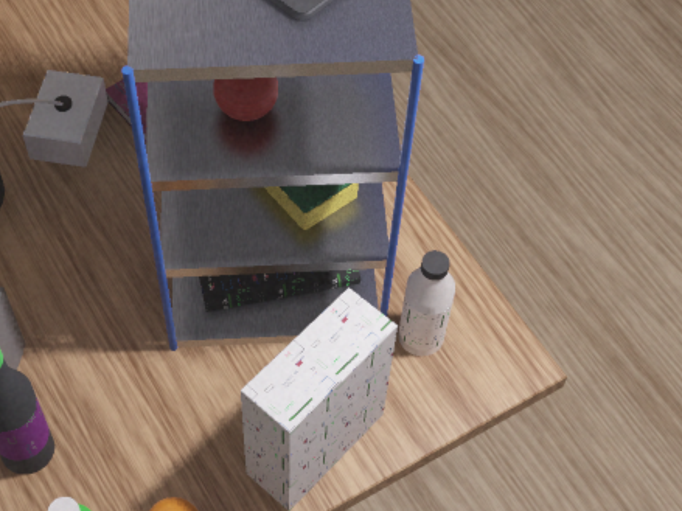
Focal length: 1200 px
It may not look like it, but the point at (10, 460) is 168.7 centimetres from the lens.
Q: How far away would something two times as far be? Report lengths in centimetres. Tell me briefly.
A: It works out to 337.4 cm.
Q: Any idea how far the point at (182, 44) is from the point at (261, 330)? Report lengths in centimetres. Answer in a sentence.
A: In the real scene, the point at (182, 44) and the point at (261, 330) are separated by 62.9 cm, point to point.
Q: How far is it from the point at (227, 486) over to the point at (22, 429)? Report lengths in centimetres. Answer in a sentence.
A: The distance from the point at (227, 486) to the point at (22, 429) is 30.8 cm.
